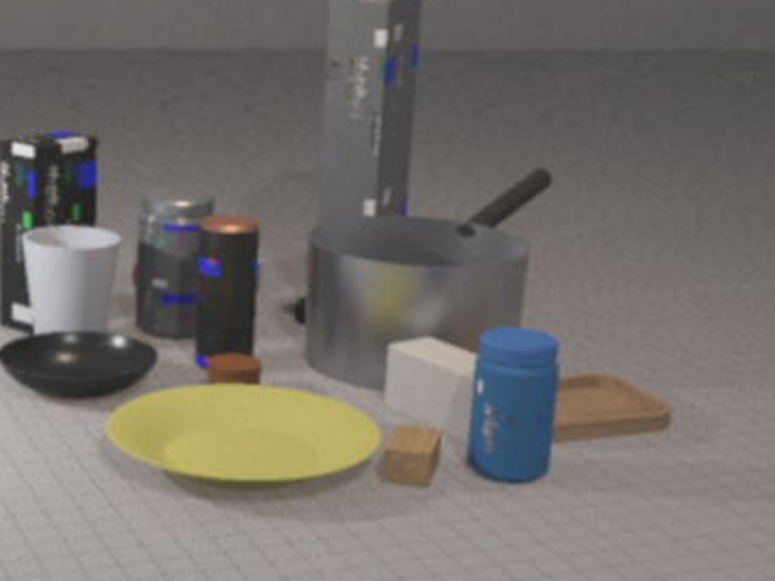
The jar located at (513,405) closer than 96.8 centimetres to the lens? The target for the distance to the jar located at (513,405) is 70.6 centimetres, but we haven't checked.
nope
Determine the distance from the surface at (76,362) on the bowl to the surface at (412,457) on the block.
36 centimetres
